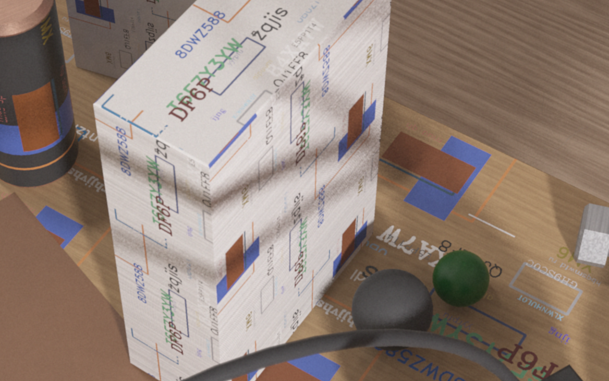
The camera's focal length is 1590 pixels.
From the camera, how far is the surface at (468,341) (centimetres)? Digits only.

84.7

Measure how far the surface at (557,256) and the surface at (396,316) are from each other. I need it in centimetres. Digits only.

12

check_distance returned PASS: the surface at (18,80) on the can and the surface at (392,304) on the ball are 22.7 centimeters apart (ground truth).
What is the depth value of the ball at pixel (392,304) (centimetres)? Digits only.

81.4

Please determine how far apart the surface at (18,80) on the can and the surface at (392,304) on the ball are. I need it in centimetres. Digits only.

22.7

